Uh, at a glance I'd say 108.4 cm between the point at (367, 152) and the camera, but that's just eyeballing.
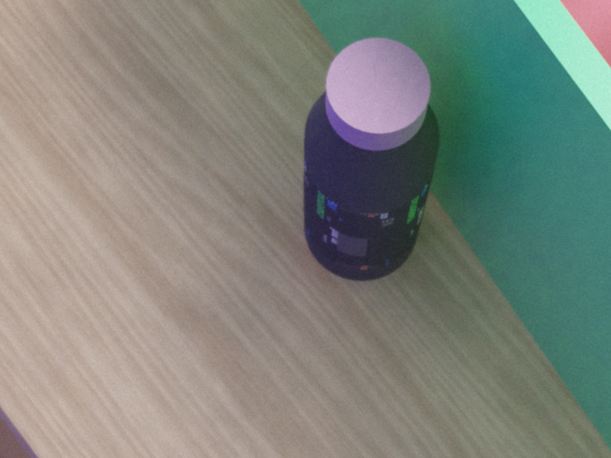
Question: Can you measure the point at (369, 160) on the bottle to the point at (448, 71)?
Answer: 4.3 cm

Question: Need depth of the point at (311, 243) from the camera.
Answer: 50.6 cm

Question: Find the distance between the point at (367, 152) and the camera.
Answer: 41.2 cm

